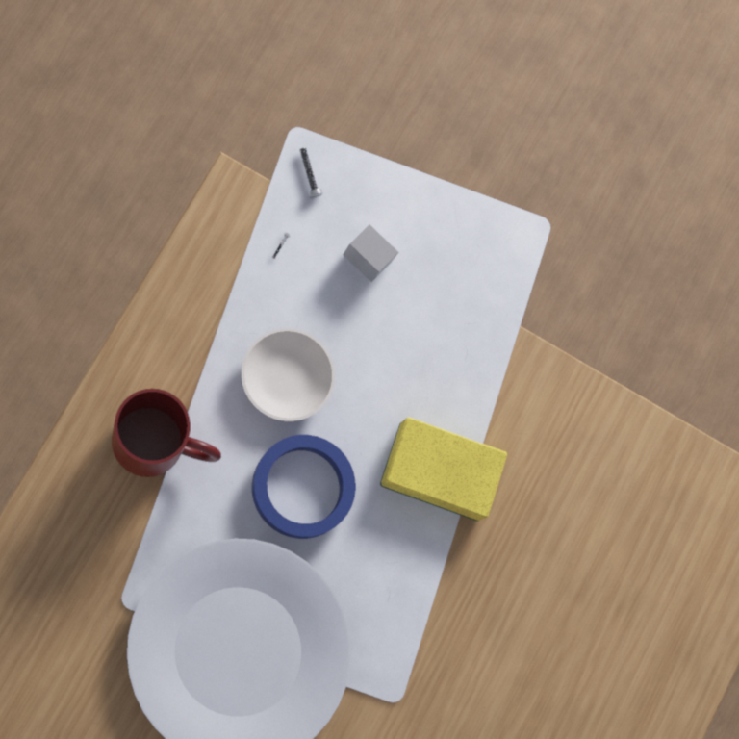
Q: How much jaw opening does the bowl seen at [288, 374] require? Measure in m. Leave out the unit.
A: 0.09
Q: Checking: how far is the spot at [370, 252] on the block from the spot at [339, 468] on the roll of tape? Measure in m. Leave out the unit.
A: 0.22
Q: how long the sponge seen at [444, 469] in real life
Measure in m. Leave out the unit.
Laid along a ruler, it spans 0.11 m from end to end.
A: 0.11
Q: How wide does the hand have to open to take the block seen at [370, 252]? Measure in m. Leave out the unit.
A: 0.04
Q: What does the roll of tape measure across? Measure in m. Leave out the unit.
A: 0.1
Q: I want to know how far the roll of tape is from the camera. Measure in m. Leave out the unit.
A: 1.57
